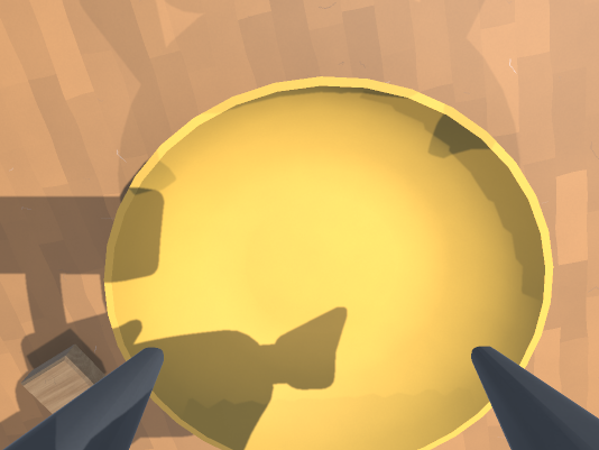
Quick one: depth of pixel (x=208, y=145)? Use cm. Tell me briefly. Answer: Pixel (x=208, y=145) sits 17.1cm from the camera.
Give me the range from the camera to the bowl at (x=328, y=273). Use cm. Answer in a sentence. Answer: The camera sees the bowl at (x=328, y=273) at a depth of 21.5cm.
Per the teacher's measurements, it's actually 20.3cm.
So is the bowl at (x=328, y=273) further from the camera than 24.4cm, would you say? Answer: no
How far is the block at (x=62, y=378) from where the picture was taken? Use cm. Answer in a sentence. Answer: The camera sees the block at (x=62, y=378) at a depth of 21.5cm.
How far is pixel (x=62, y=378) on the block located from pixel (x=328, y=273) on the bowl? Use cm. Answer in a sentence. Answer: As the crow flies, pixel (x=62, y=378) on the block to pixel (x=328, y=273) on the bowl is 13.8cm.
